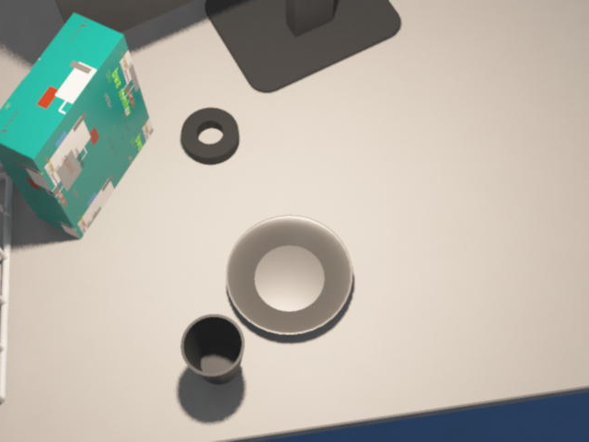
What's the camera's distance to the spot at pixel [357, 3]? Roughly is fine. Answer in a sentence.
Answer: I'd say 114 cm.
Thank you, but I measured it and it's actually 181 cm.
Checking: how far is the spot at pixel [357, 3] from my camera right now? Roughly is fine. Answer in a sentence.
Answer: It's 181 cm.
